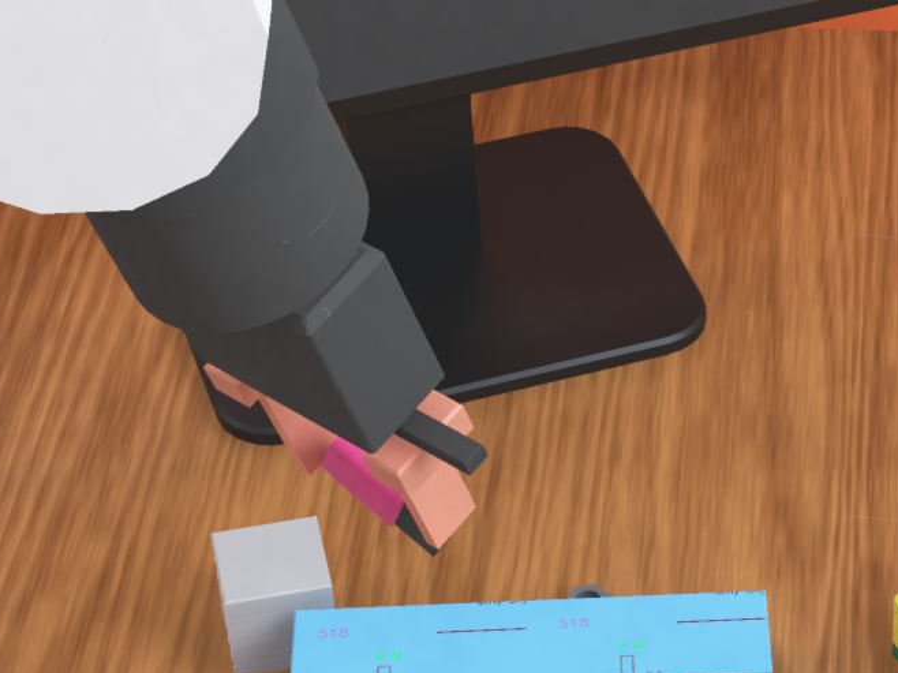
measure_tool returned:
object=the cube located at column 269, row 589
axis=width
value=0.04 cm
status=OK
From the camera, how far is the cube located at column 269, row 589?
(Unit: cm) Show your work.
0.04 cm can't be right, so I'll go by the picture.
Physical size ≈ 4.2 cm
Edges: (223, 606), (332, 587)
Size in the image = √((332 - 223)² + (606 - 587)²) = 111 px
Focal length ≈ 3270 px
Depth = focal length · physical size / size in the image = 3270 · 4.2 / 111 = 123.7 cm
